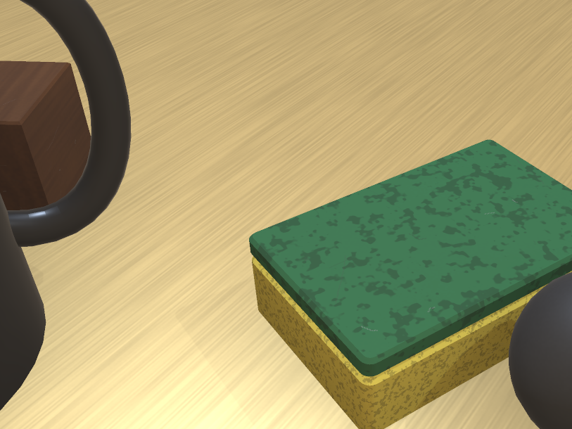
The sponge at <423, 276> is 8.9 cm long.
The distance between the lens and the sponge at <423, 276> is 18.3 cm.
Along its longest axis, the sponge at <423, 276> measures 8.9 cm.
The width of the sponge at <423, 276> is 6 cm.
